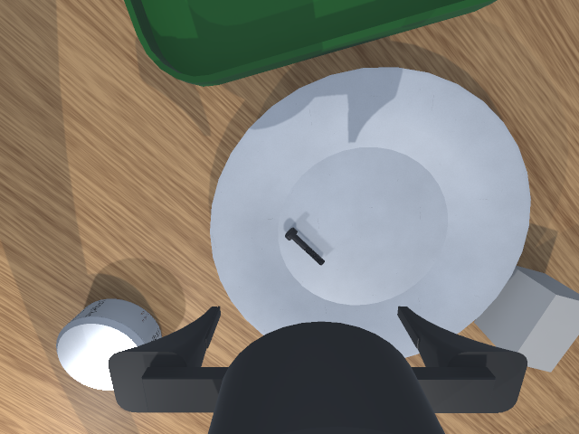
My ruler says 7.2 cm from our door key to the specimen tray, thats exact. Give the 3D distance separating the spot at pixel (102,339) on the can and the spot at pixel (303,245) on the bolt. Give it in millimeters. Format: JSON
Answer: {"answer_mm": 197}
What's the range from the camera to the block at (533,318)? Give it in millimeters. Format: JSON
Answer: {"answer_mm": 232}
